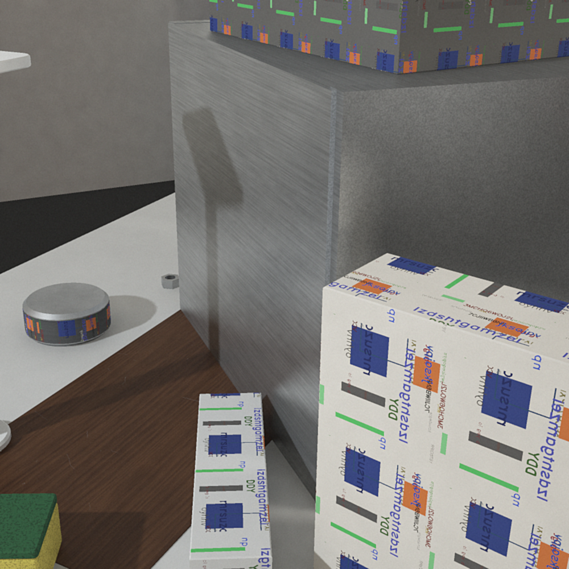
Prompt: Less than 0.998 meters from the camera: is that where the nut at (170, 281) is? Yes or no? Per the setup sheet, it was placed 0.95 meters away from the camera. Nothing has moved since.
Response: Yes

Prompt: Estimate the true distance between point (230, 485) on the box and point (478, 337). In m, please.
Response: I get 0.23 meters.

